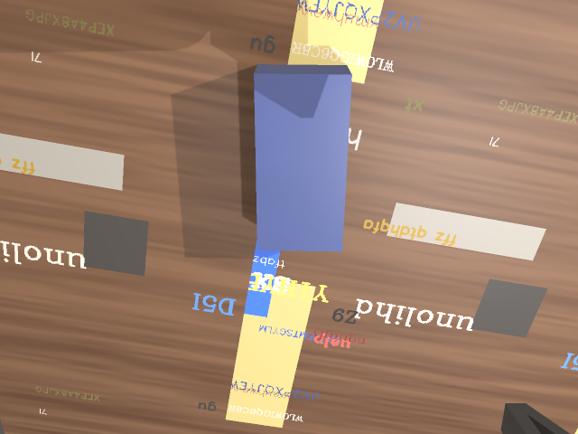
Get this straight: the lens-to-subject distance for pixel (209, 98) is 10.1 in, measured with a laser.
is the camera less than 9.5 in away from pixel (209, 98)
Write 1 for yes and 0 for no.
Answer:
0
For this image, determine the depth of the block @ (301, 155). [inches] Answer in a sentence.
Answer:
The block @ (301, 155) is at a depth of 9.5 in.
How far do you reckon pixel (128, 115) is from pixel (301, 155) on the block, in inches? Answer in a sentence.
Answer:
Taking depth into account, pixel (301, 155) on the block and pixel (128, 115) are 3.5 in apart.
